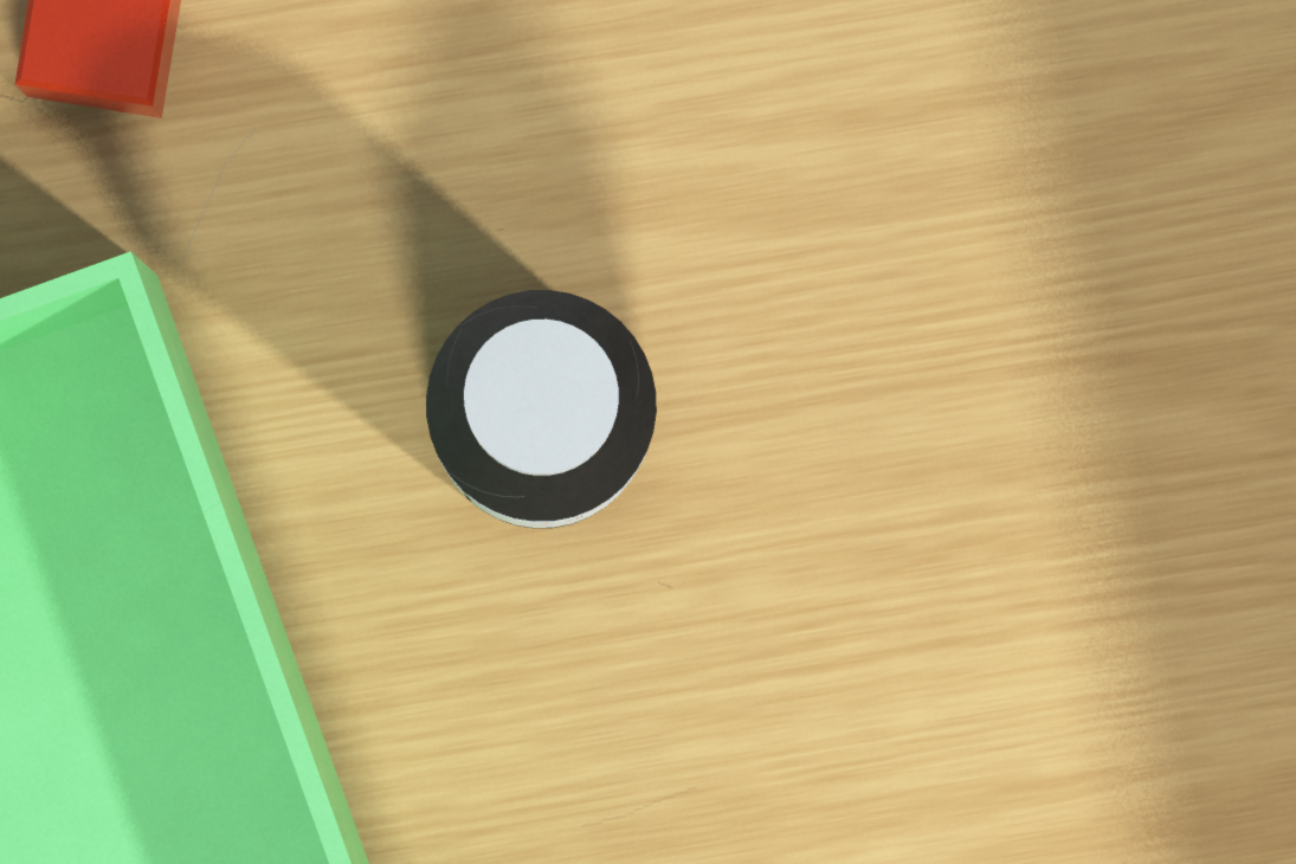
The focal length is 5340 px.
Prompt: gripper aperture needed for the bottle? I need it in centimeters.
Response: about 4.6 centimeters

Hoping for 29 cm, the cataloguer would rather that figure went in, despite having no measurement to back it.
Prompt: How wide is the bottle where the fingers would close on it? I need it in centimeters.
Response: about 4.6 centimeters

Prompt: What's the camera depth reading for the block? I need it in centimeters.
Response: about 114.1 centimeters

